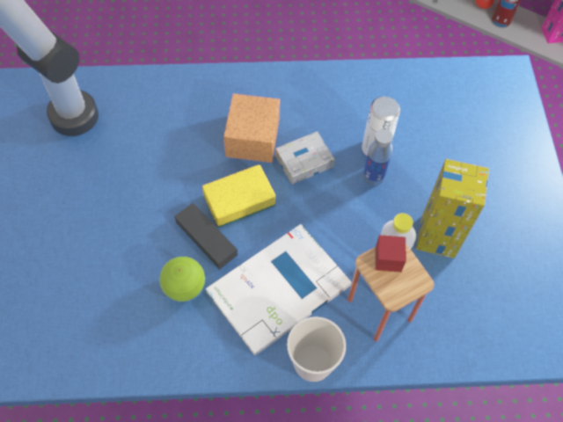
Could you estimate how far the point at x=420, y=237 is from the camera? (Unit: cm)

Approx. 120.5 cm.

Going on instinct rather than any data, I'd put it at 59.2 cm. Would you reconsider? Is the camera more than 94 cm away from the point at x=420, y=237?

Yes.

